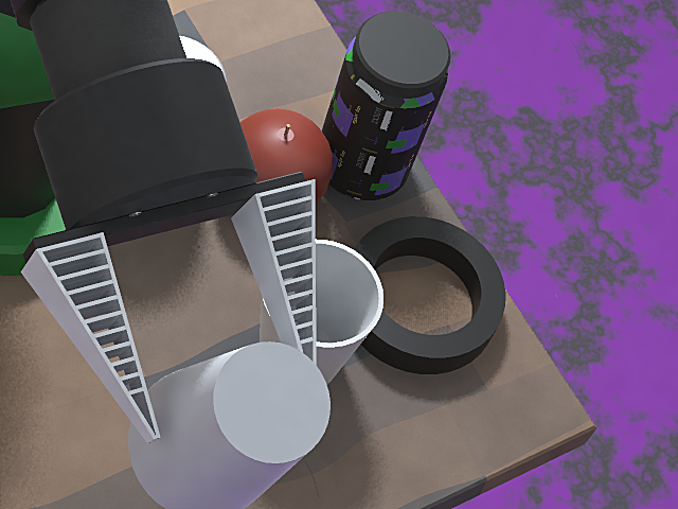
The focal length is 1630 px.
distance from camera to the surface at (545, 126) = 215.7 centimeters.
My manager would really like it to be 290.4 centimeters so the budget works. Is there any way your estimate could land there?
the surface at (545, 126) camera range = 215.7 centimeters.
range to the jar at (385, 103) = 105.8 centimeters.
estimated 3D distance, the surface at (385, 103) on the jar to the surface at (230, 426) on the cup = 48 centimeters.
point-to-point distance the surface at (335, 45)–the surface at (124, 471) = 38.3 centimeters.
